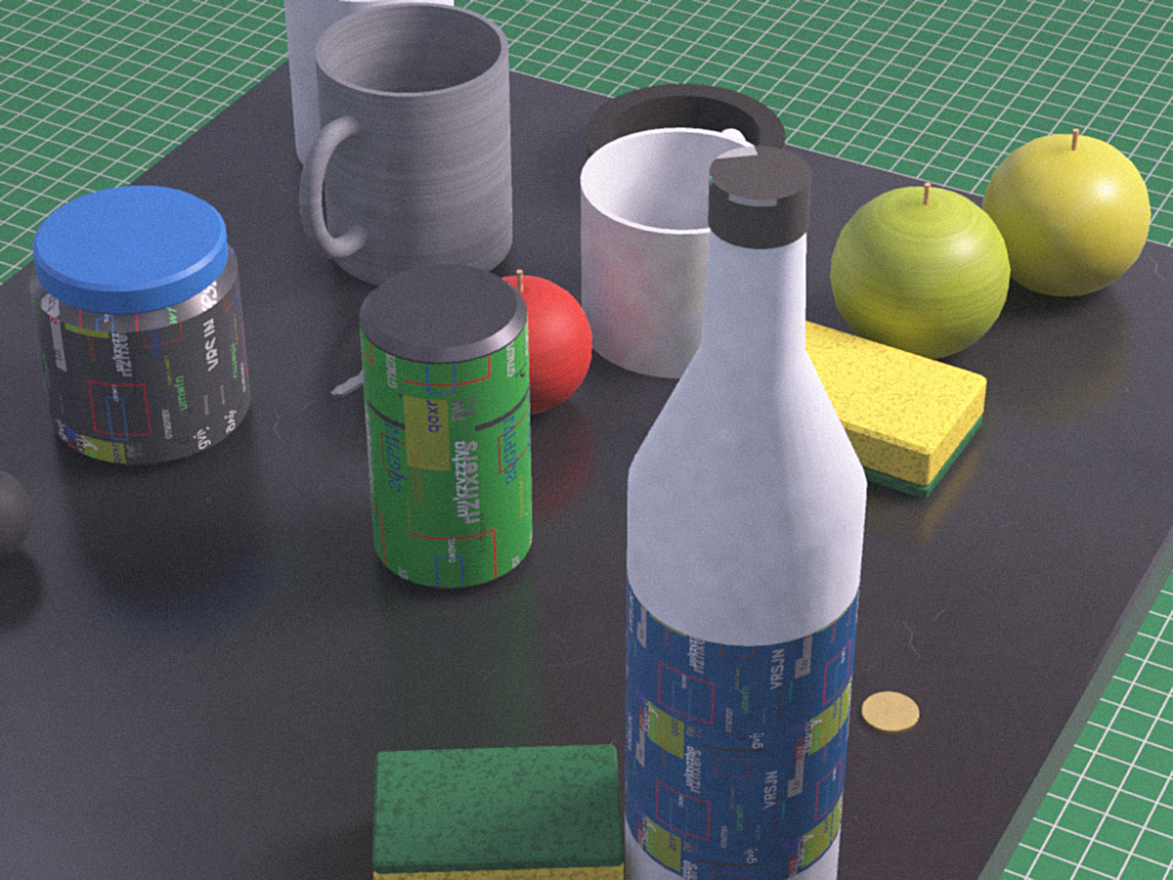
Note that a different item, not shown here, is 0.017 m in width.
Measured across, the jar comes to 0.087 m.
